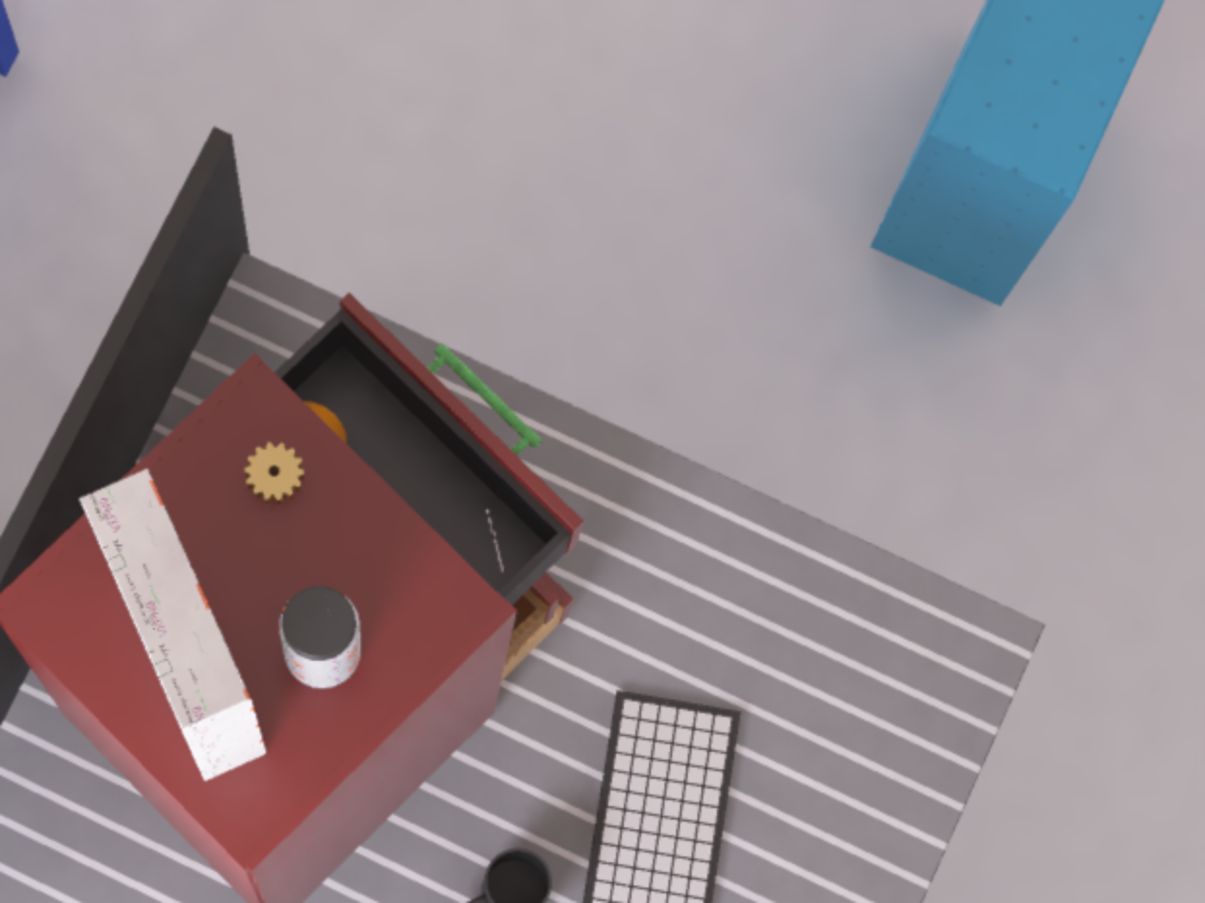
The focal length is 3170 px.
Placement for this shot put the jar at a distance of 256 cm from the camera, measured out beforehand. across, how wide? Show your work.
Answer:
Distance = 256.0 cm (as stated)
Endpoints: (284, 644), (358, 629)
Size in the image = √((358 − 284)² + (644 − 629)²) = 76 px
True size = distance × size in the image ÷ focal length = 256.0 × 76 ÷ 3170 = 6.1 cm
